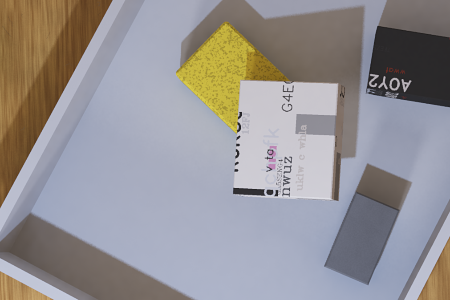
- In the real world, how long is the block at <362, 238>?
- 6.1 centimeters.
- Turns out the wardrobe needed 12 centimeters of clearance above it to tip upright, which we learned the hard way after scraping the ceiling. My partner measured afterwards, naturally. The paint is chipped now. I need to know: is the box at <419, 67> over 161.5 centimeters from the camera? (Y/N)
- N.
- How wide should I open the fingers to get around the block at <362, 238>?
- 3.6 centimeters.
